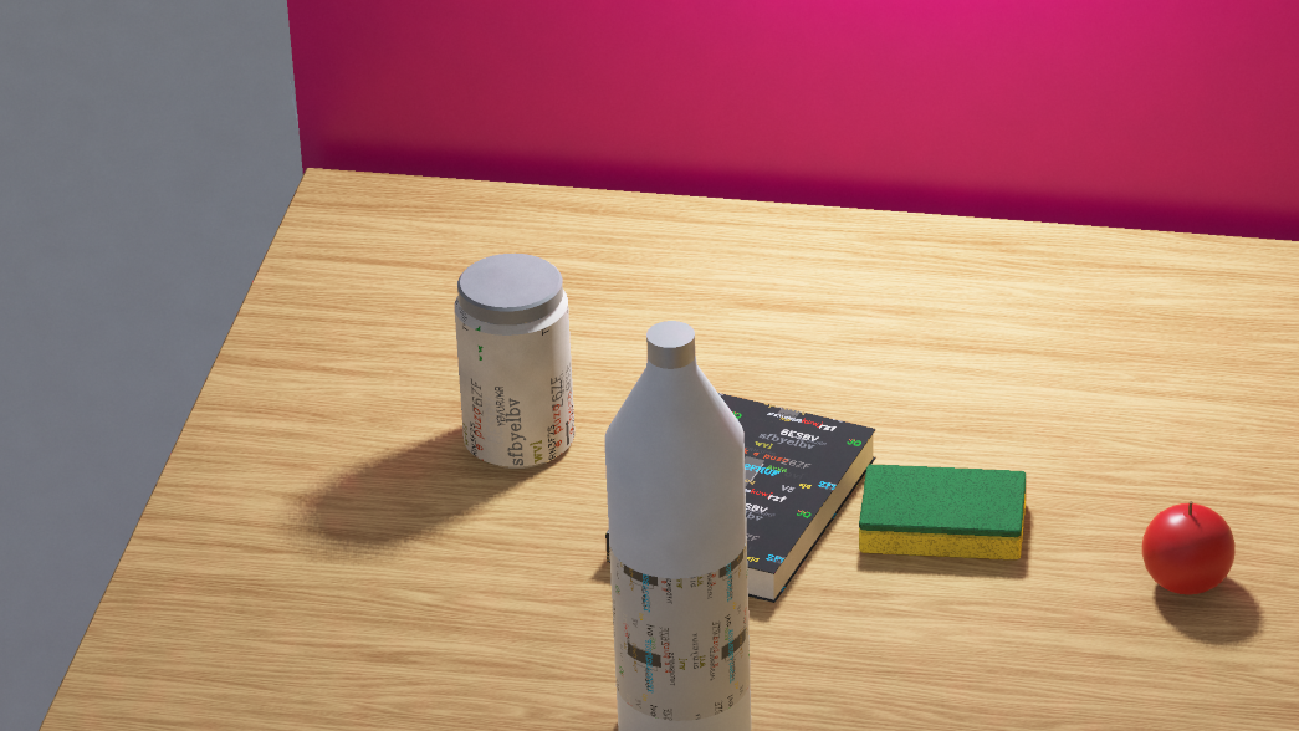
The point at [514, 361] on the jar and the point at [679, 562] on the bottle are 36 cm apart.
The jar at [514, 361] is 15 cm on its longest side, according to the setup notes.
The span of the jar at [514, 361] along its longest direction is 15 cm.
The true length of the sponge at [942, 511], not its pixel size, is 11 cm.
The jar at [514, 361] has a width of 8 cm.
